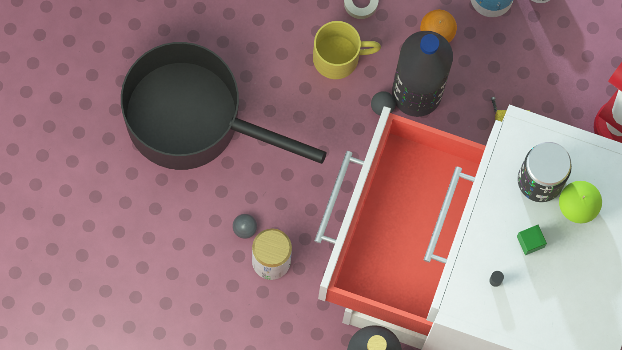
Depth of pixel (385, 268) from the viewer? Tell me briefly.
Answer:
4.1 m.
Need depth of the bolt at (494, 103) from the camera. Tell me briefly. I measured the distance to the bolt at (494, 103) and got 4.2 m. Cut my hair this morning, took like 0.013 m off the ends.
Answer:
I'll go with the given 4.2 m.
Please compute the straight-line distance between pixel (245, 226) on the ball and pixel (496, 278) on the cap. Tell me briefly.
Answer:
0.6 m
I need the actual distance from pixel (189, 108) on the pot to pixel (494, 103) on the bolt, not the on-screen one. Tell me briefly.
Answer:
Straight line: 0.5 m.
